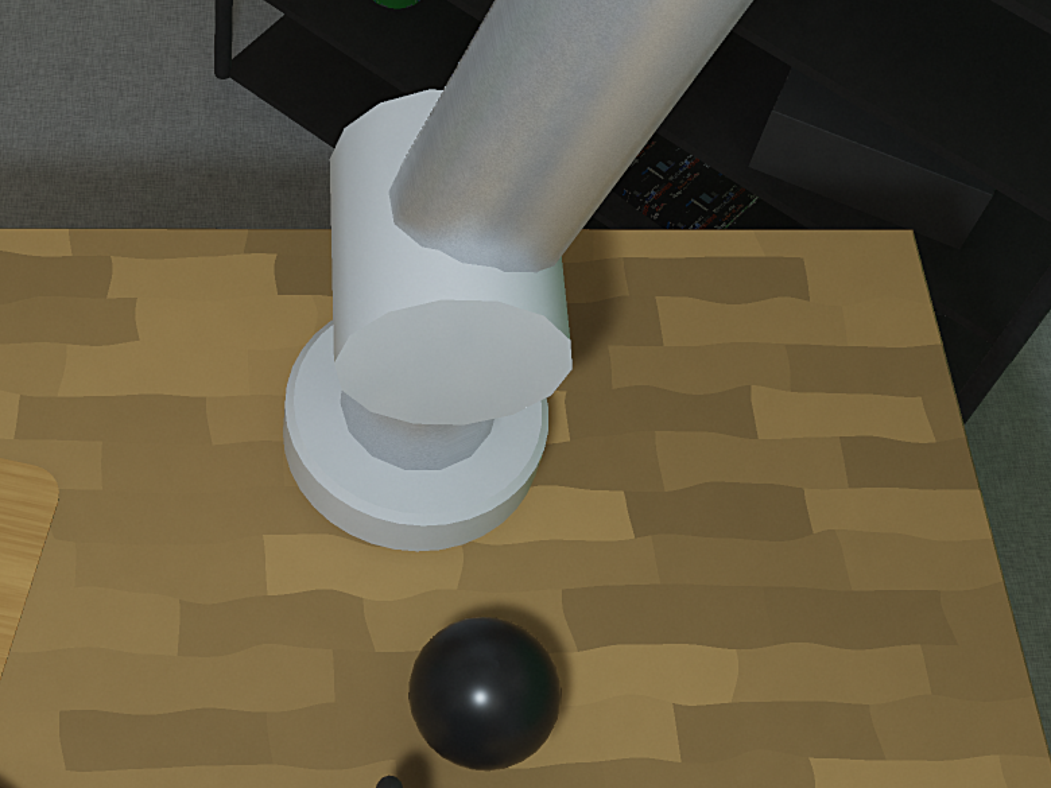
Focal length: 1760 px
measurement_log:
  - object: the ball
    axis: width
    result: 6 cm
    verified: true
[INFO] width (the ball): 6 cm
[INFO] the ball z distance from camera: 69 cm
